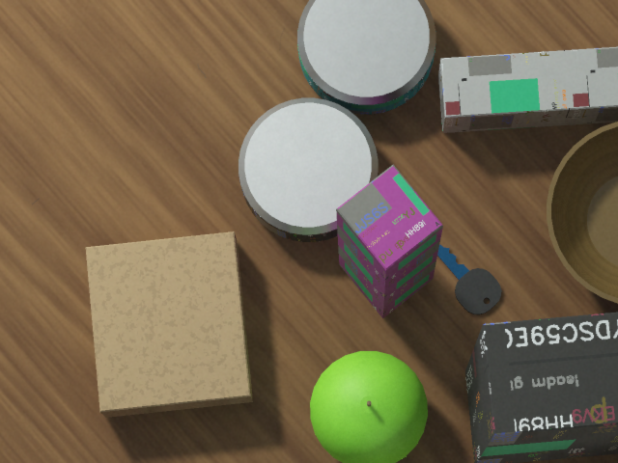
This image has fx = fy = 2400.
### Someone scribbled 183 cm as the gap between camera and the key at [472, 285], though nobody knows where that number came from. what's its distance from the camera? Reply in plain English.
I'd say 147 cm.

